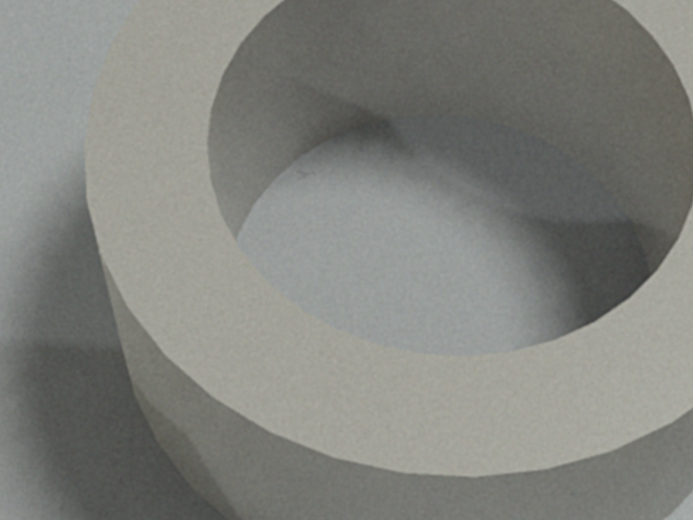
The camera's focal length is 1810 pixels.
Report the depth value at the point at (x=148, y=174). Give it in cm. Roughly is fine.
28 cm
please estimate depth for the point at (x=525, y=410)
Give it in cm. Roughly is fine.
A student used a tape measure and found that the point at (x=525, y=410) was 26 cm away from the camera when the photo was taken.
26 cm
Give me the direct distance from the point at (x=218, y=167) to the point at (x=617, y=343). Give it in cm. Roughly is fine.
8 cm
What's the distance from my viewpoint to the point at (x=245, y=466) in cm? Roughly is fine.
28 cm
